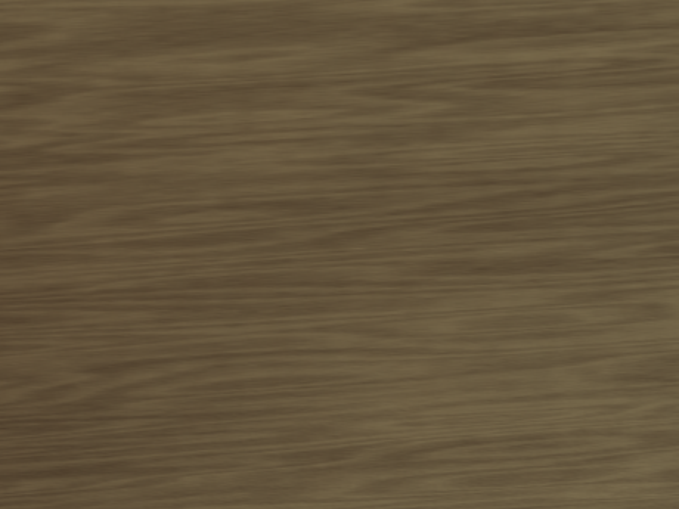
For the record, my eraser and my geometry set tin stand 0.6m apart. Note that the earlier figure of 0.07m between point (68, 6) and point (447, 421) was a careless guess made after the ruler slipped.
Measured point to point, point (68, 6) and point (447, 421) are 0.24m apart.
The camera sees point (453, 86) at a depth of 0.72m.
